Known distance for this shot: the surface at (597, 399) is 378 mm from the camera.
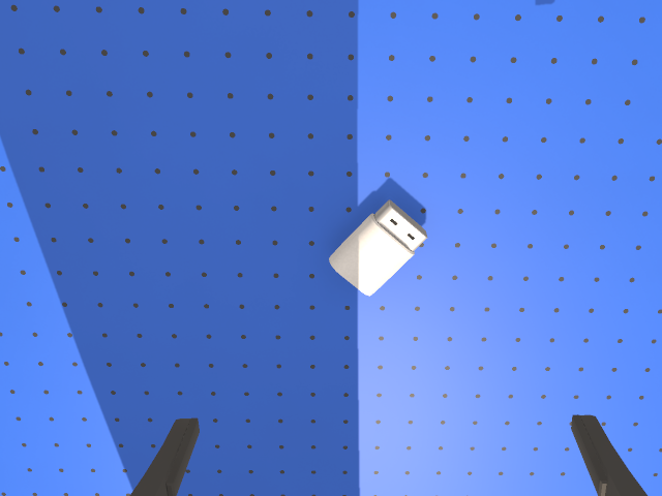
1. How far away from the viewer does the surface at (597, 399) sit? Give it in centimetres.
37.8 cm.
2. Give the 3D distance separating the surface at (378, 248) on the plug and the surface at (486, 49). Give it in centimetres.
10 cm.
